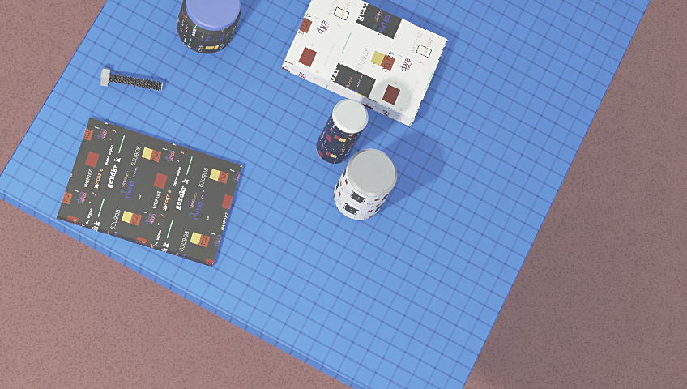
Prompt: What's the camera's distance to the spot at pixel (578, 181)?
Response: Looks like 4 metres.

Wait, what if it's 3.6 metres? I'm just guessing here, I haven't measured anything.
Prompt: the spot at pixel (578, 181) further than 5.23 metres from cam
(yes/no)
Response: no

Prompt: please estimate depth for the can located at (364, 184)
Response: 3.06 metres or so.

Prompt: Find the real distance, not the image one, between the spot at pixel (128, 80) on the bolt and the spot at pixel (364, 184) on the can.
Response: Straight line: 0.39 metres.

